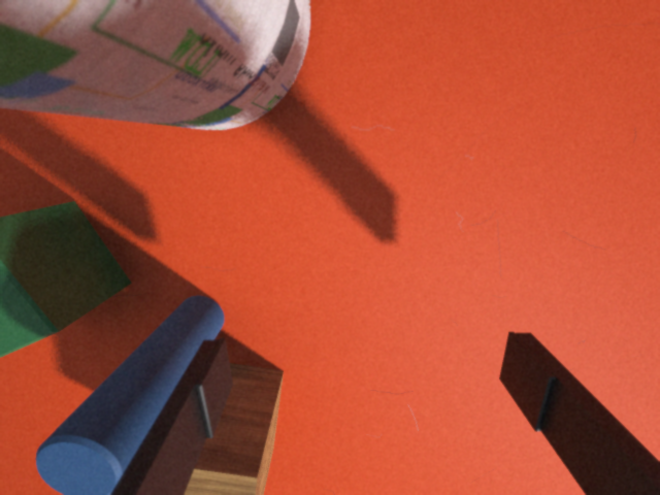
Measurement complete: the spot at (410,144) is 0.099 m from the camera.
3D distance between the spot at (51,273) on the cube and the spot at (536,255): 0.153 m
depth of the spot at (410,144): 0.099 m
